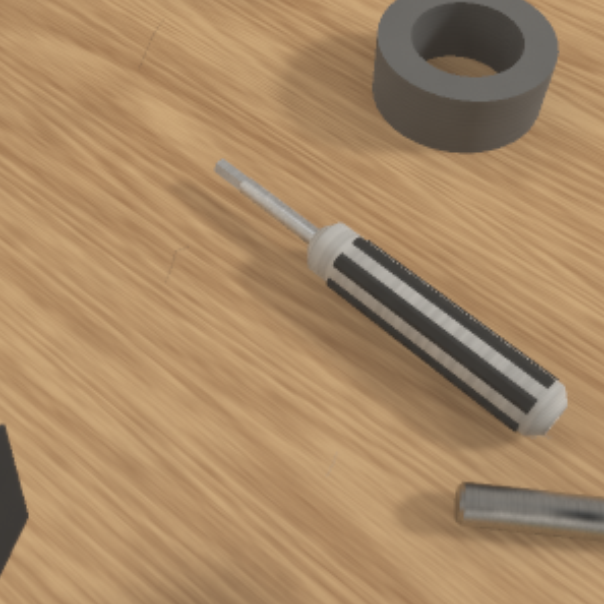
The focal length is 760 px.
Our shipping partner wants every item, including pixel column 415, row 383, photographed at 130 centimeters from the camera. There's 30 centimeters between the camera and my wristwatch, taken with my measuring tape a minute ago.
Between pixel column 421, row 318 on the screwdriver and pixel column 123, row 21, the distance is 14.8 centimeters.
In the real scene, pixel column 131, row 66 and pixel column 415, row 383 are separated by 13.5 centimeters, point to point.
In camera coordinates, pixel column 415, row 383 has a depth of 17.6 centimeters.
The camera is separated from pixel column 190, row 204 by 20.6 centimeters.
